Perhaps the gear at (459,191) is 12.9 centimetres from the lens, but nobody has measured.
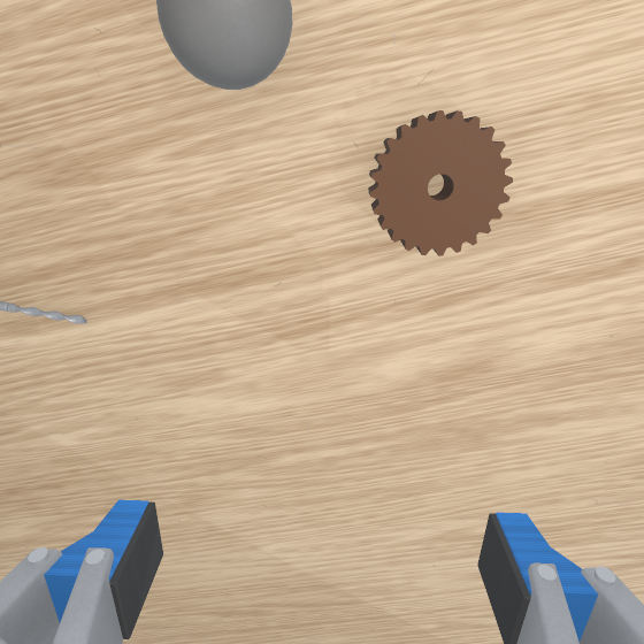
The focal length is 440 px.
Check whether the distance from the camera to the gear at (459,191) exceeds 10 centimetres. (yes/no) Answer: yes
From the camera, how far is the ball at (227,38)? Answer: 12.2 centimetres
